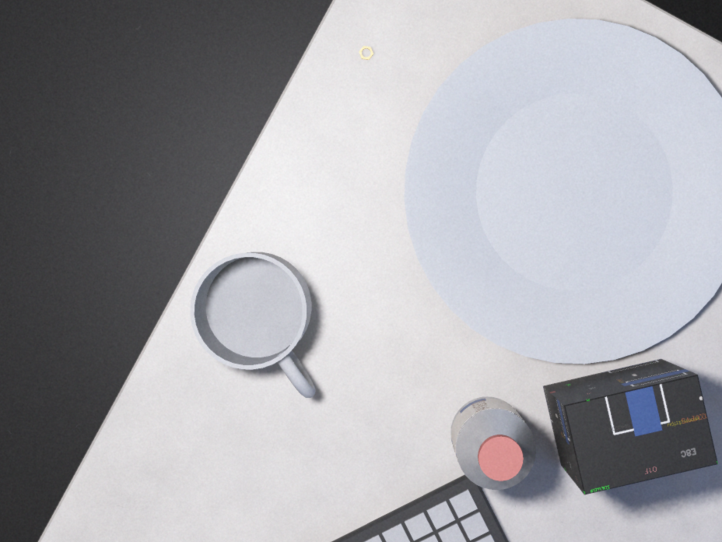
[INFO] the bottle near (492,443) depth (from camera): 119.7 cm
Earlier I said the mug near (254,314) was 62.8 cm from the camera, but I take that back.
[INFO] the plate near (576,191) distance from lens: 134.7 cm
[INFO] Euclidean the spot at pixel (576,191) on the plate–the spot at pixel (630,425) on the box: 22.5 cm
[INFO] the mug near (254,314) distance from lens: 135.2 cm
